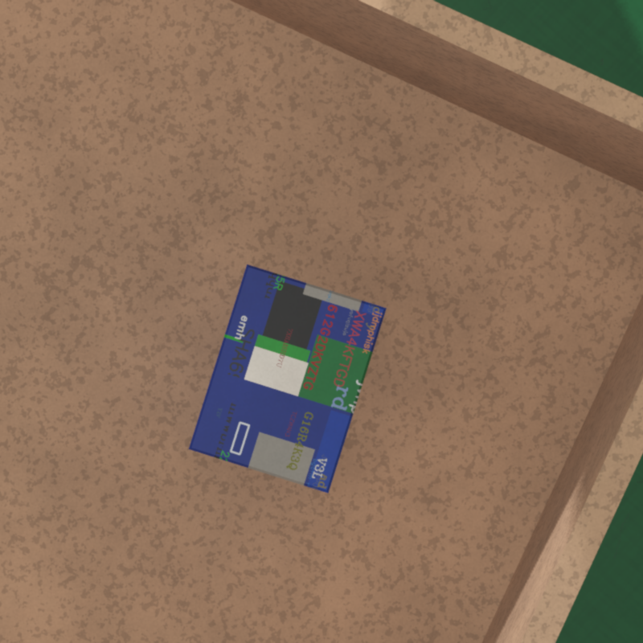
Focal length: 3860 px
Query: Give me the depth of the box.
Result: 1.3 metres
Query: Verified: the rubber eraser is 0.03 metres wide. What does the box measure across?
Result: 0.05 metres
